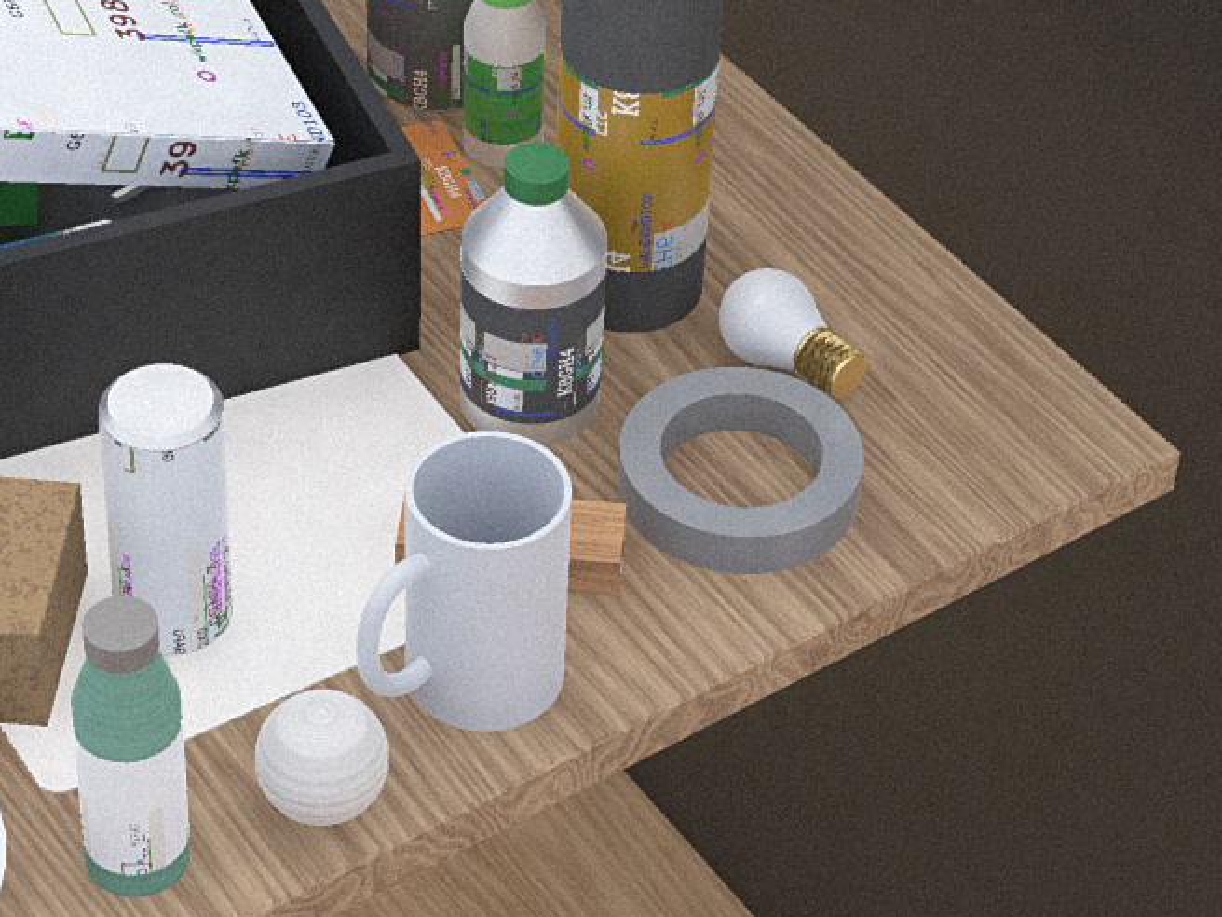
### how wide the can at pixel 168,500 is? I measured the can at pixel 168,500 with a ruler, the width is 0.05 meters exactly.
That's given as 0.05 meters.

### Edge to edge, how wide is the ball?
0.05 meters wide.

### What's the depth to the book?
It's 1.55 meters away.

